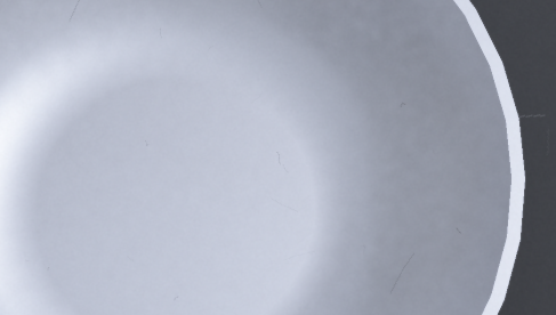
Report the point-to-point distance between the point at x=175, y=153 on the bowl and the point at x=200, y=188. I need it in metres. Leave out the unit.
0.011

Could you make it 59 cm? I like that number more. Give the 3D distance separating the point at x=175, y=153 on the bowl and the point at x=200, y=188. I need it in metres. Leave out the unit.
0.011

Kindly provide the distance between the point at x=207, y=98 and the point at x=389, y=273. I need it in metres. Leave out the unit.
0.064

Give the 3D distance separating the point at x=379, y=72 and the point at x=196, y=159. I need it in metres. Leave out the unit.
0.049

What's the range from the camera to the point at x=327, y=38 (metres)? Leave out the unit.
0.419

